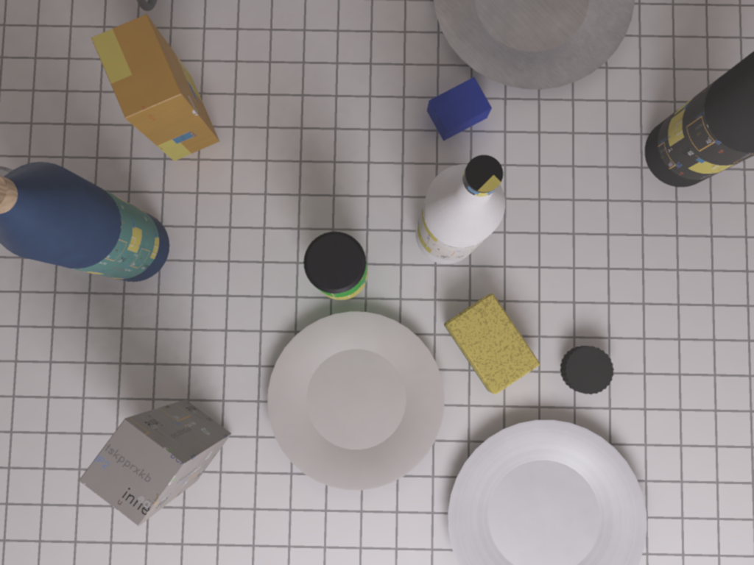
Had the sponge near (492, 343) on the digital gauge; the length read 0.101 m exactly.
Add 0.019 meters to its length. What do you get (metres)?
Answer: 0.12 meters
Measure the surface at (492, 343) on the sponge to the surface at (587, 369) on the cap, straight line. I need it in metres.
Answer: approximately 0.118 meters
